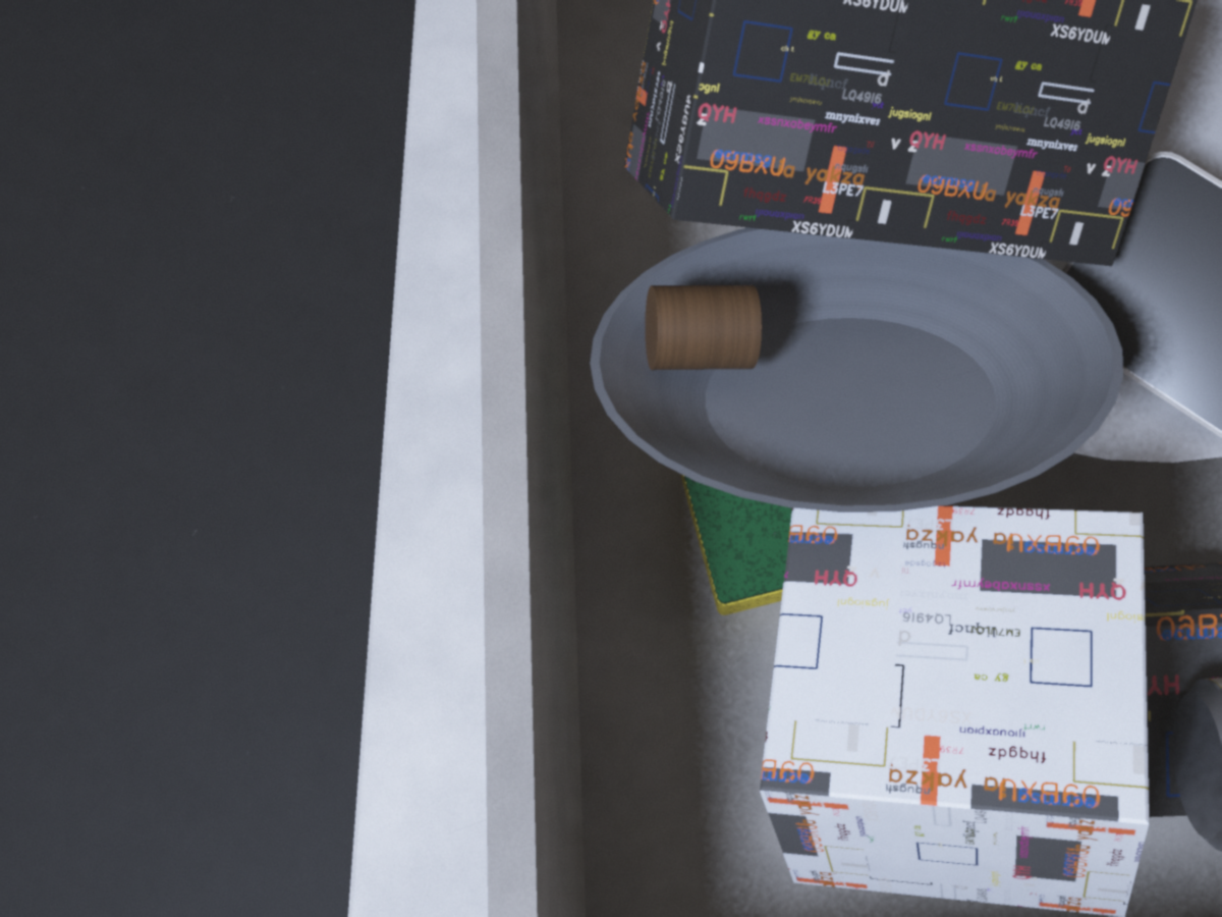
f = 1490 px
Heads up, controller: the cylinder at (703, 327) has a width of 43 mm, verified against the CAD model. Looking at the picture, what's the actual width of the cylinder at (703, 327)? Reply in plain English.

The width of the cylinder at (703, 327) is 43 mm.

